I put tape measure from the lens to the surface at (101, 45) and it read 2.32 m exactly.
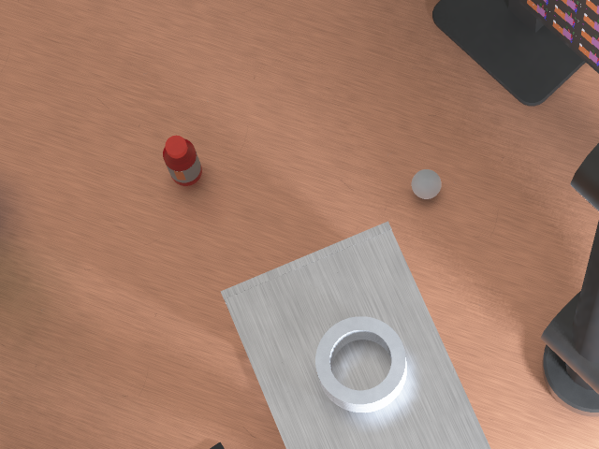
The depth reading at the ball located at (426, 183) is 2.19 m.
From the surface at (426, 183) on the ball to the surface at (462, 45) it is 0.19 m.
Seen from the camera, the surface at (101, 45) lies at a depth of 2.32 m.
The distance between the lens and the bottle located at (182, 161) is 2.19 m.
